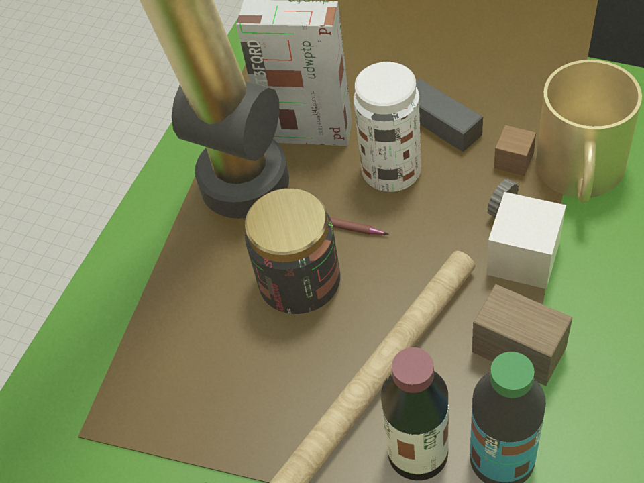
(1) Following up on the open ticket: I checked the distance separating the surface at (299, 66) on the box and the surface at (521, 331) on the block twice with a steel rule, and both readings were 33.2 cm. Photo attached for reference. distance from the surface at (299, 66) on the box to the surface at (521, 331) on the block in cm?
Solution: I get 33.2 cm.
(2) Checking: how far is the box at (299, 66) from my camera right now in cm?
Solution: The camera is 93.6 cm from the box at (299, 66).
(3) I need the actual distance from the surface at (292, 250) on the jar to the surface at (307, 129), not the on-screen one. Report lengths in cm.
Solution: It comes to 22 cm.
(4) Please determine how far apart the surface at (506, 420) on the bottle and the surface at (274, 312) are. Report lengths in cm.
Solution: It comes to 28.5 cm.
